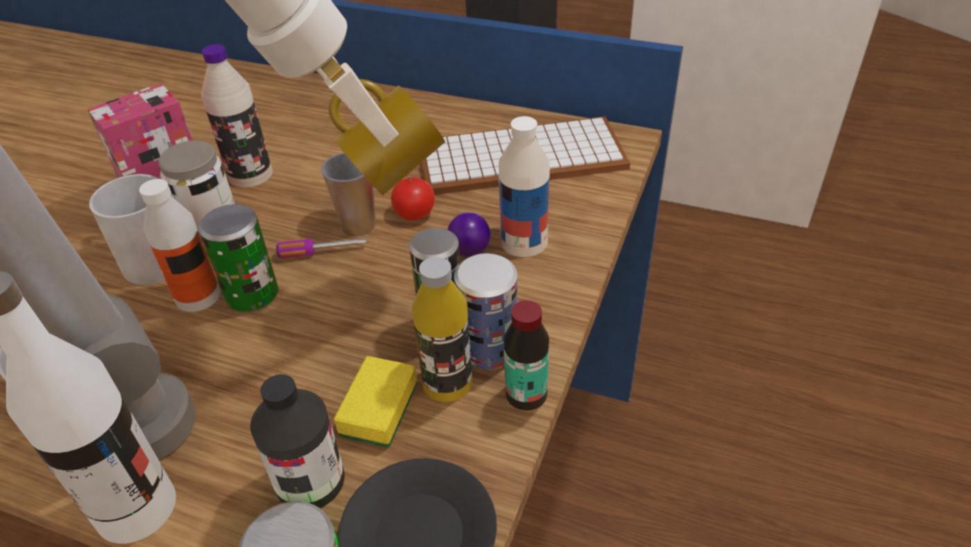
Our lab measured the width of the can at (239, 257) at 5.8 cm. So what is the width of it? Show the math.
Physical span = 5.8 cm (as stated)
Answer: 5.8 cm
